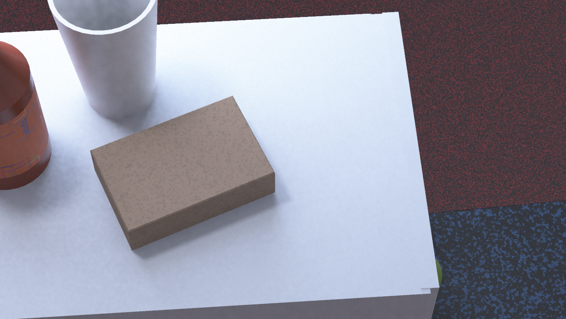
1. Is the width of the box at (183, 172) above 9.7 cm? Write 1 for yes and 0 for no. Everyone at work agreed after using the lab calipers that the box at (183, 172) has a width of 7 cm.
0
